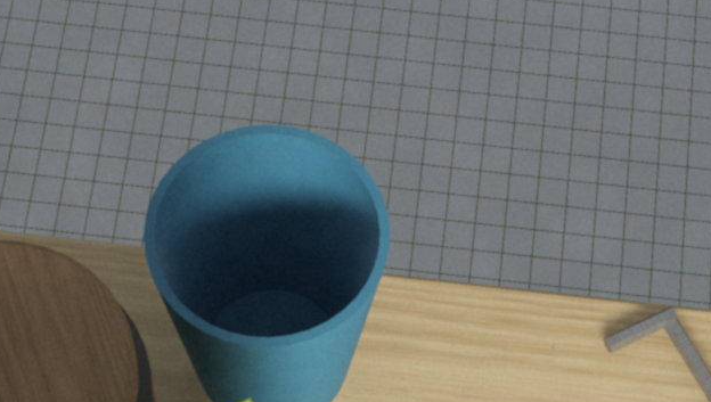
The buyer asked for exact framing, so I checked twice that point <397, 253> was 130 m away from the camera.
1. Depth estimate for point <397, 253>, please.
That 130 m doesn't fit this picture. I'd estimate 1.688 m.
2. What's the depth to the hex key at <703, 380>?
Approx. 0.749 m.
